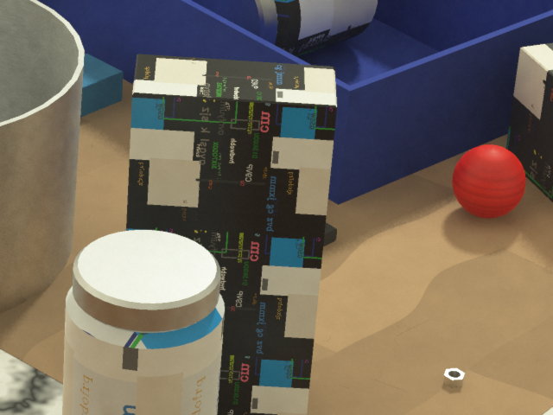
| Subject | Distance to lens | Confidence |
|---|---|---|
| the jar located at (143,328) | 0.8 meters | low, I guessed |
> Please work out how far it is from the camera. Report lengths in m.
0.94 meters
